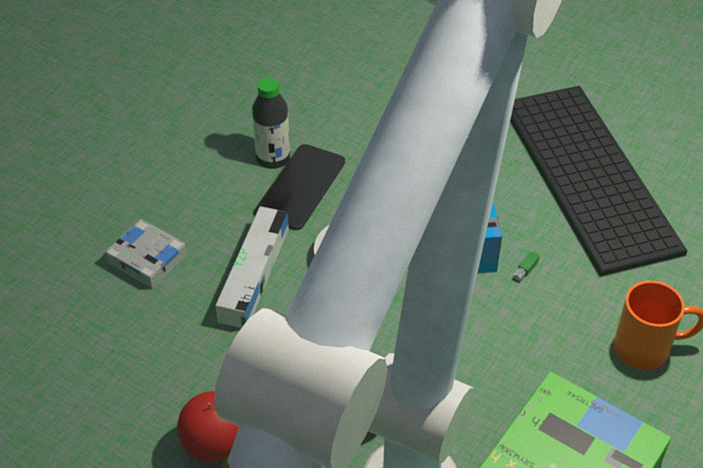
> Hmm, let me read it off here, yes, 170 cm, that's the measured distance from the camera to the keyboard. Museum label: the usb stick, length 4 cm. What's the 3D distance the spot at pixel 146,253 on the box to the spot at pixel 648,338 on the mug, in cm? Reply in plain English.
I get 67 cm.
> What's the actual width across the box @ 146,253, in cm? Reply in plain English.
8 cm wide.
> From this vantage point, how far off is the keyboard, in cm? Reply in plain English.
That's 170 cm.
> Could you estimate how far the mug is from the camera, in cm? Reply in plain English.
The camera is 146 cm from the mug.
